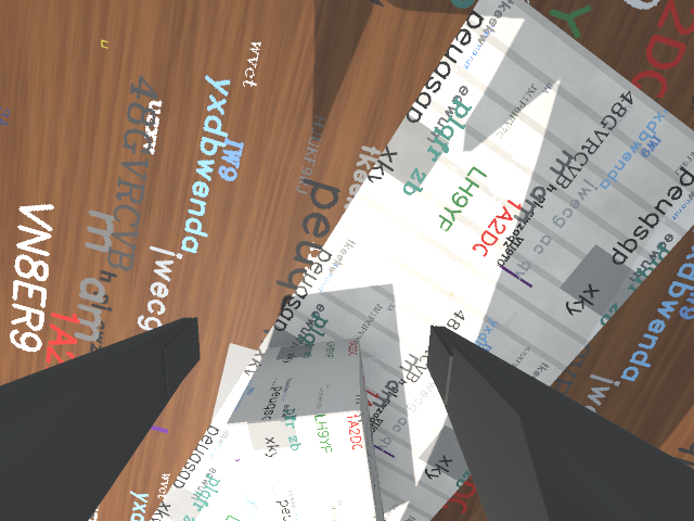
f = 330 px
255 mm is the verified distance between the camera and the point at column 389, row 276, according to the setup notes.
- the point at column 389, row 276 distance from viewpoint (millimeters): 255
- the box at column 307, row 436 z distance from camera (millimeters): 185
